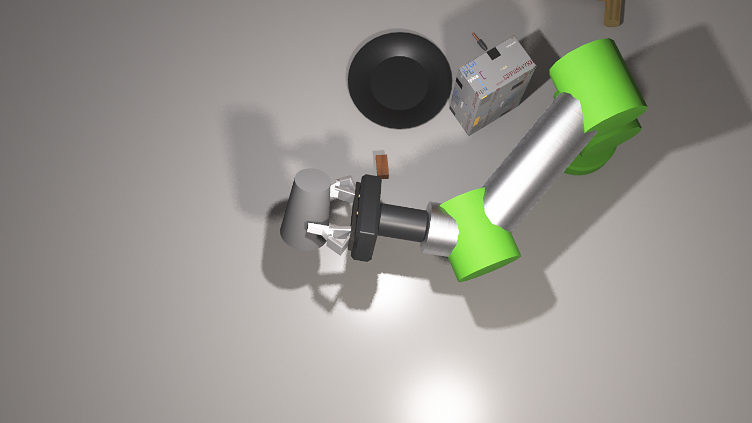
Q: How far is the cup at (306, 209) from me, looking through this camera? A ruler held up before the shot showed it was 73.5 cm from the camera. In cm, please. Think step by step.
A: Depth = 73.5 cm, as given
There's nothing to calculate: the depth is 73.5 cm.
